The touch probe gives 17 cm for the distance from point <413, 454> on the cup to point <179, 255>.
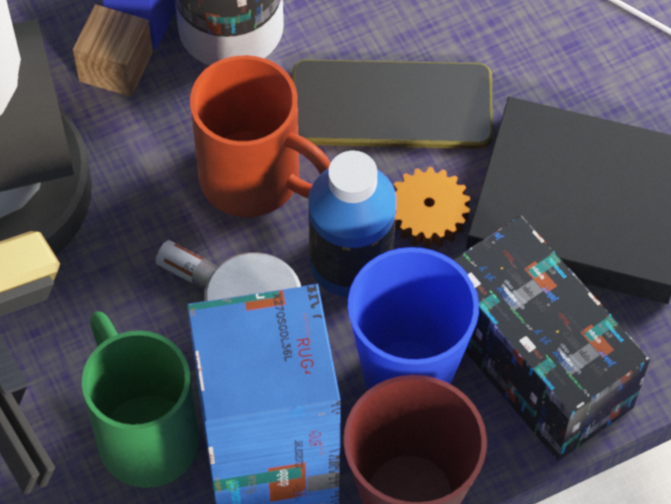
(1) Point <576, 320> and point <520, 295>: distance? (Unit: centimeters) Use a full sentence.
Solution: The segment joining point <576, 320> and point <520, 295> has a length of 3.1 cm.
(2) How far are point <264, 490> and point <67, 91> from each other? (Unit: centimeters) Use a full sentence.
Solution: A straight line from point <264, 490> to point <67, 91> would be 30.6 cm long.
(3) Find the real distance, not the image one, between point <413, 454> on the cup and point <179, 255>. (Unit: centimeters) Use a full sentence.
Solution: The segment joining point <413, 454> on the cup and point <179, 255> has a length of 17 cm.
